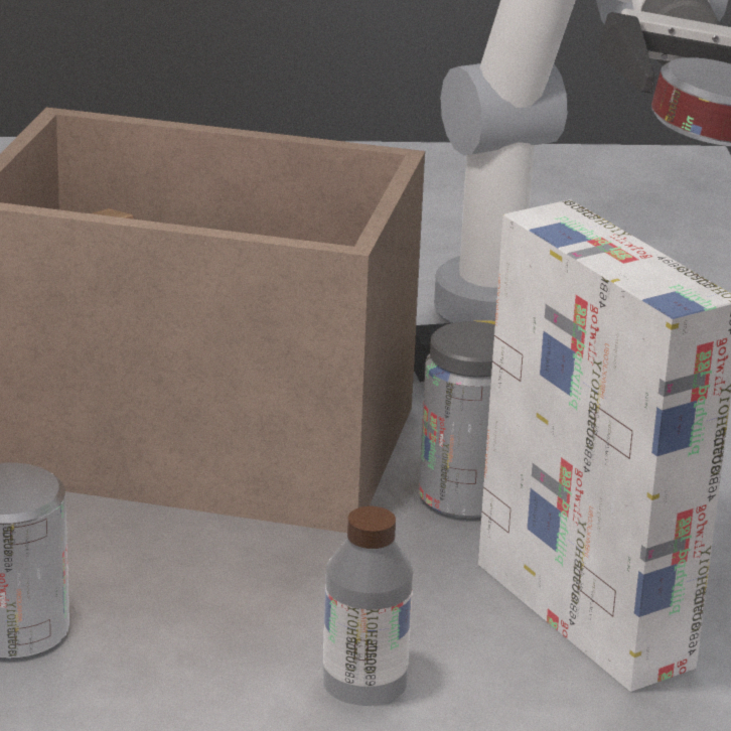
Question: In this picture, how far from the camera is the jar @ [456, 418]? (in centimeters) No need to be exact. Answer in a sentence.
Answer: The depth is 159 cm.

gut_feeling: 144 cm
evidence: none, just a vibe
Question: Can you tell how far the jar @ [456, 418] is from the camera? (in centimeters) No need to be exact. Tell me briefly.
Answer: Close to 159 cm.

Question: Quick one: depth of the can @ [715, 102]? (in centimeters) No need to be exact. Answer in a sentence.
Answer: I'd say 152 cm.

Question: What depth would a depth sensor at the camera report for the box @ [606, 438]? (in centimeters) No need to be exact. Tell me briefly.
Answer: Roughly 141 cm from the viewpoint.

